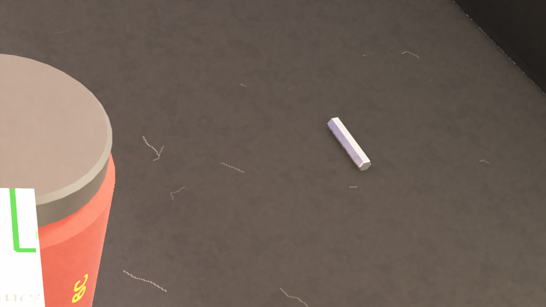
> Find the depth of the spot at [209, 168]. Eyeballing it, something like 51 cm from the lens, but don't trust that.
62 cm
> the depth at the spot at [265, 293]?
57 cm
